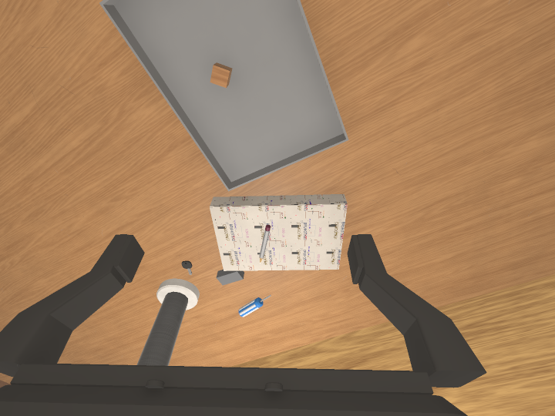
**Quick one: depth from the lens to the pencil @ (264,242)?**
approximately 47.6 cm

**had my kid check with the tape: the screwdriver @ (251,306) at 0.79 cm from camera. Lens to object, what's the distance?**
About 61.4 cm, going by the photo. Is 0.79 cm a typo?

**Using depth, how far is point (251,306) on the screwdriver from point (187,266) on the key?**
approximately 17.1 cm

